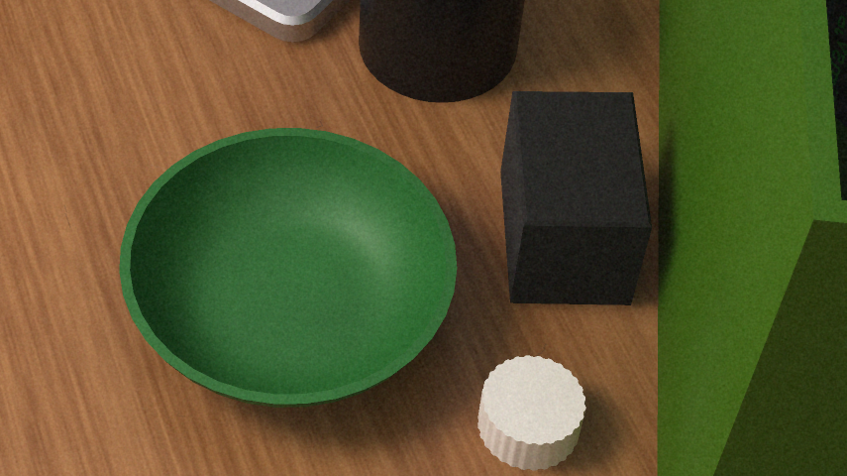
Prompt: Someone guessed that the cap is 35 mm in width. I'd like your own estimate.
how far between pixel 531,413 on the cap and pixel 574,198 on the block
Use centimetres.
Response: around 6 cm

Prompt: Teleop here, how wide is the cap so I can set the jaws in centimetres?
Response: around 2.7 cm

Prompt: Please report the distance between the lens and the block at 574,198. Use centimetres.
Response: around 47.2 cm

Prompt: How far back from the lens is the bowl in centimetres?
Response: around 50.4 cm

